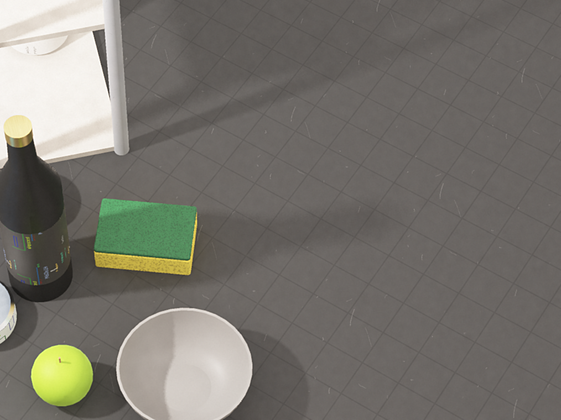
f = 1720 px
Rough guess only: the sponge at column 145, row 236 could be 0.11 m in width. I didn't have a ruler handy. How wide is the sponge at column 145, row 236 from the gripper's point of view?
0.08 m wide.

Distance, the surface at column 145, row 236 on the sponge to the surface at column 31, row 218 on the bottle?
My estimate is 0.2 m.

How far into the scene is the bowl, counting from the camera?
Looks like 1.97 m.

